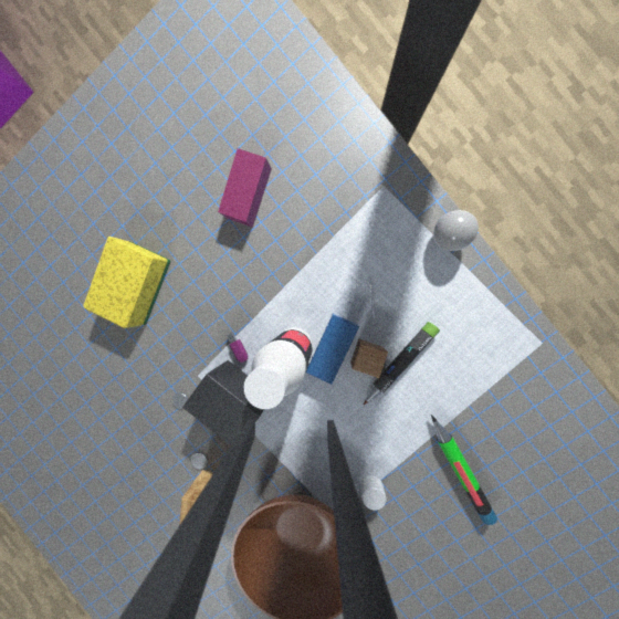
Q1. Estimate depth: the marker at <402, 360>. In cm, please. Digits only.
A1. 30

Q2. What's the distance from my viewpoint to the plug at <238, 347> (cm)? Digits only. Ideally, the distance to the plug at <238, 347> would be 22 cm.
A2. 32

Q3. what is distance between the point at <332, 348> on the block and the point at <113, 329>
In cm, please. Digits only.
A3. 30

